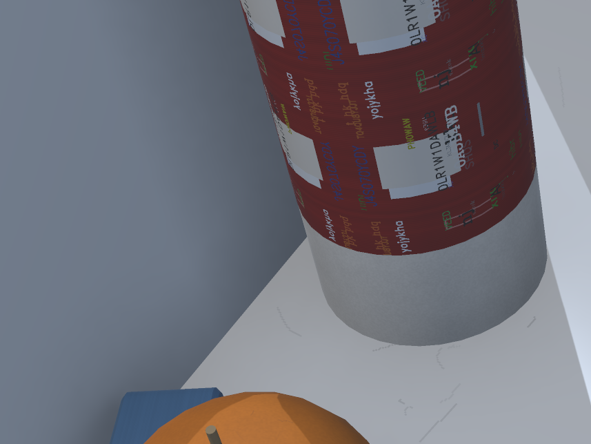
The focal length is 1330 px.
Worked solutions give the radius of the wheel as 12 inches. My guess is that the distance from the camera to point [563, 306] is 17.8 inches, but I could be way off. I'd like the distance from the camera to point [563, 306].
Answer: It's 16.5 inches away.
